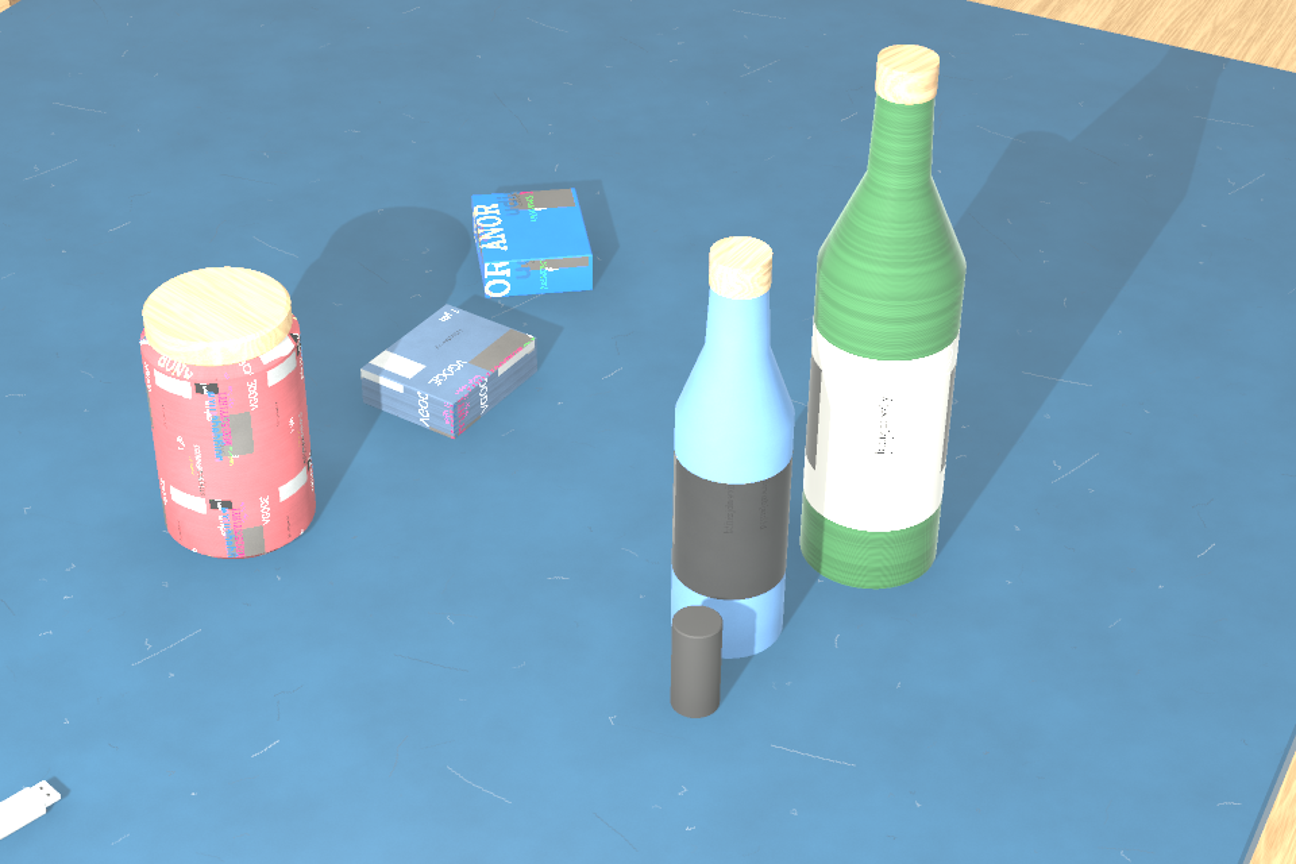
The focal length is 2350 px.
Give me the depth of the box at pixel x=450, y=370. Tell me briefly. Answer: I'd estimate 140 centimetres.
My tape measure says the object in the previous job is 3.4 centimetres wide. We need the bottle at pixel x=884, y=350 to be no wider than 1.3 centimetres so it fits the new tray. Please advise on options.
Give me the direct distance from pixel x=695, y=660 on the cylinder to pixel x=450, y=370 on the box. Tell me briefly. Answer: Roughly 30.8 centimetres.
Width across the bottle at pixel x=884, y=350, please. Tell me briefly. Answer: 7.4 centimetres wide.
